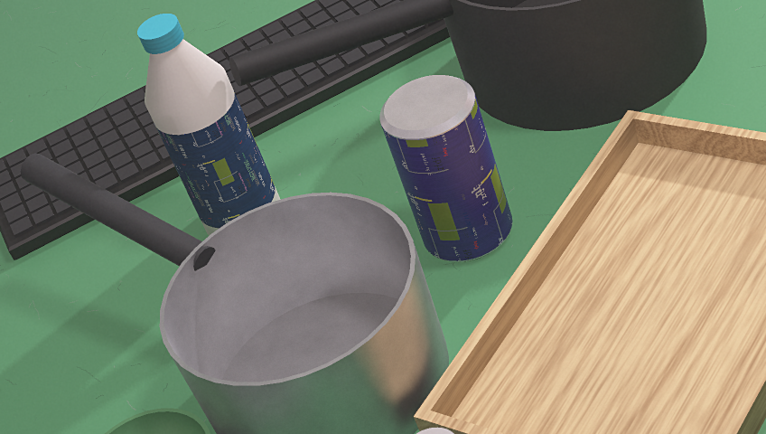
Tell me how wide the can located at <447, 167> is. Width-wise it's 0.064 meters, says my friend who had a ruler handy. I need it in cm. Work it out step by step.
Real size ~ 6.4 cm (your figure)
Answer: 6.4 cm
